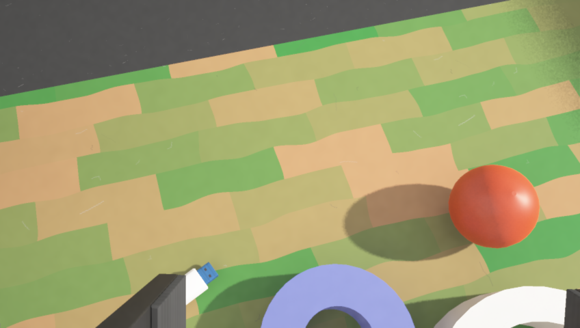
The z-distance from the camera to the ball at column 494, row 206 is 20.3cm.
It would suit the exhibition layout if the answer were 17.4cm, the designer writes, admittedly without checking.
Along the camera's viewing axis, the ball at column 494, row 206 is 20.3cm out.
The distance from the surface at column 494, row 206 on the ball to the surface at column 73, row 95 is 21.9cm.
